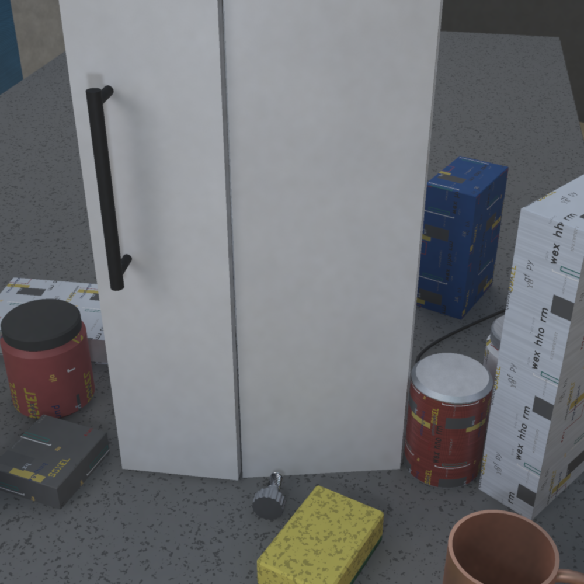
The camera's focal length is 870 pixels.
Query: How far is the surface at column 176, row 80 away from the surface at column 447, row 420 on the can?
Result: 14.8 inches
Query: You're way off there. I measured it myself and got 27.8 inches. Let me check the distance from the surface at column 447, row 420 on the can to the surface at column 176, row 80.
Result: 27.8 inches
